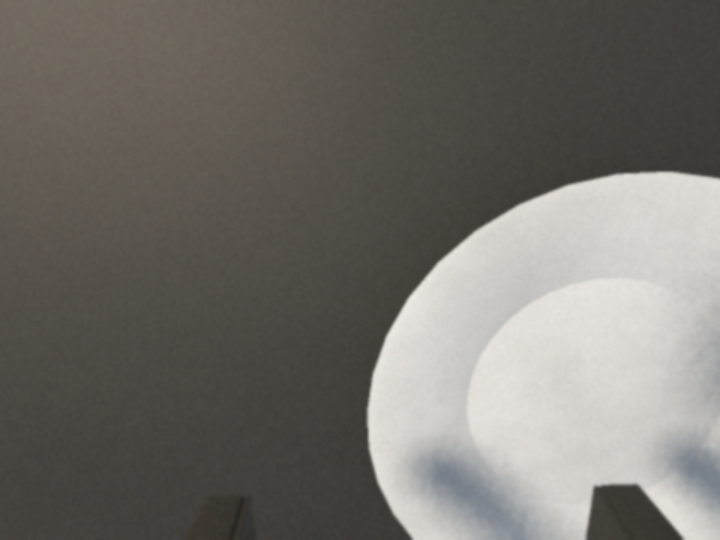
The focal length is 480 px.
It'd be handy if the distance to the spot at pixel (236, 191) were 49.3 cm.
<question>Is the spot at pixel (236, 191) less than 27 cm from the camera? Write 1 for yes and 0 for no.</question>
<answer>1</answer>
